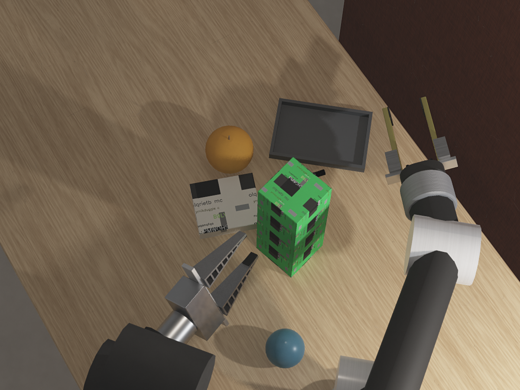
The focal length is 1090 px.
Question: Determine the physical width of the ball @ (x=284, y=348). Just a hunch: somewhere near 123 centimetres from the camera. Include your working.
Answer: Depth ~ 154.8 cm
Edges: (265, 348), (304, 348)
Size in the image = 304 - 265 = 39 px
True size = depth * size in the image / focal length = 154.8 * 39 / 1090 = 5.5 cm
